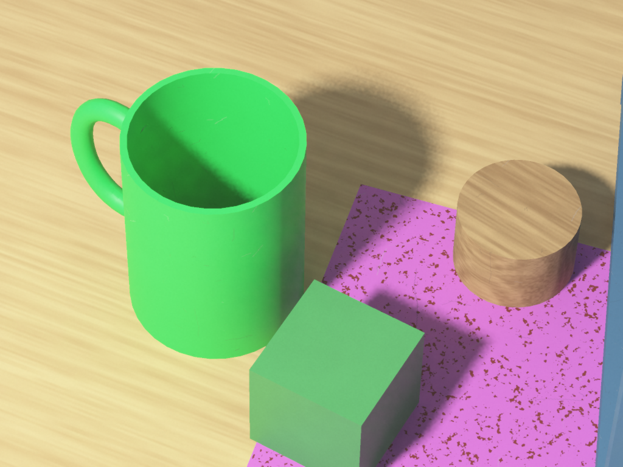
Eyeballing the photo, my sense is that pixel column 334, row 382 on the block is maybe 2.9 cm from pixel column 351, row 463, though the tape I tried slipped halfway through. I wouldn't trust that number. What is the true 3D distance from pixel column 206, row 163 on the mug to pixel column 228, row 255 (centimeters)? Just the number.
8.1

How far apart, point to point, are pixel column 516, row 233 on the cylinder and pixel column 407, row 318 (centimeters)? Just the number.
6.3

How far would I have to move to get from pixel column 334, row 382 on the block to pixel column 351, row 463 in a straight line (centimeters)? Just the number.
3.8

